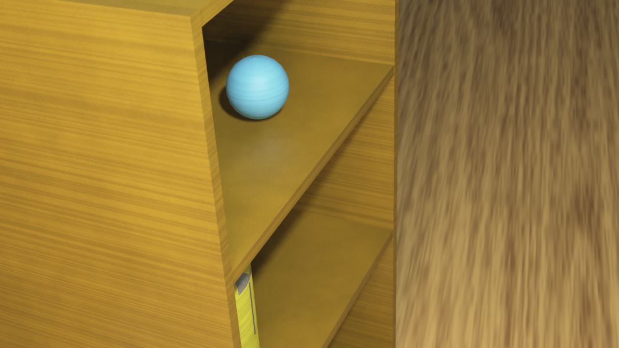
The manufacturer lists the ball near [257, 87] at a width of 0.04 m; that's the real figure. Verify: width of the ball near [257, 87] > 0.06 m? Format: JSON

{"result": false}

